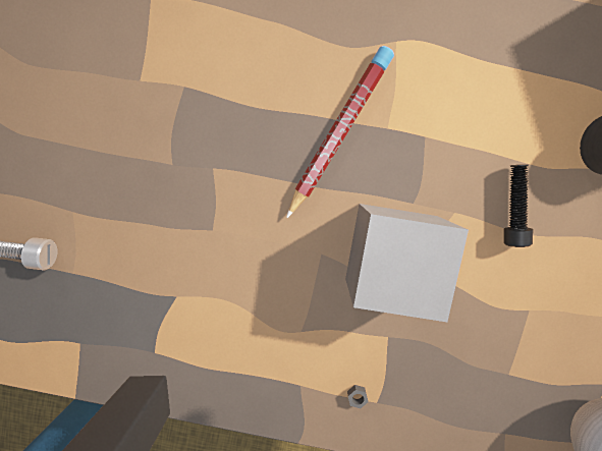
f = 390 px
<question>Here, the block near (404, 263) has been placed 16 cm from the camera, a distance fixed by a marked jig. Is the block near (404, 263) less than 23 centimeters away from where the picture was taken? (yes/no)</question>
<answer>yes</answer>
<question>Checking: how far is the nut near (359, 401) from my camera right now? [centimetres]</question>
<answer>21.1 centimeters</answer>
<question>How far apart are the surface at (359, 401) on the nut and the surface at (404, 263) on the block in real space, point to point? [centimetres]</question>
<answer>9.6 centimeters</answer>
